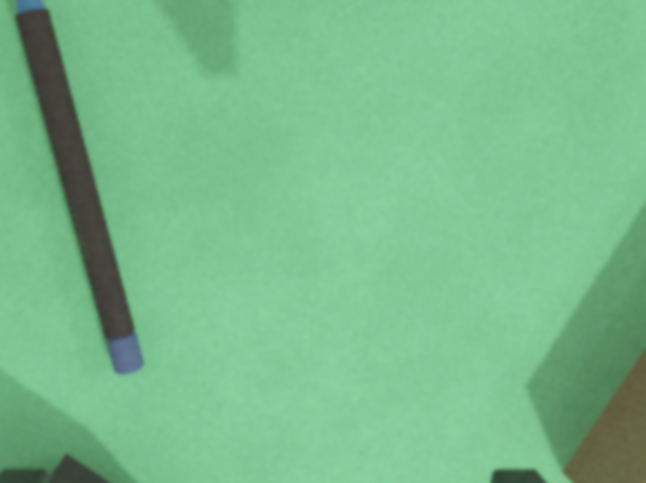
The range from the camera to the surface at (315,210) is 21 centimetres.
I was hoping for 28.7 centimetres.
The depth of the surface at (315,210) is 21 centimetres.
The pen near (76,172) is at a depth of 19.3 centimetres.
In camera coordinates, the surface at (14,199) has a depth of 20.1 centimetres.
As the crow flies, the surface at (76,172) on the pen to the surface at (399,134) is 8.9 centimetres.
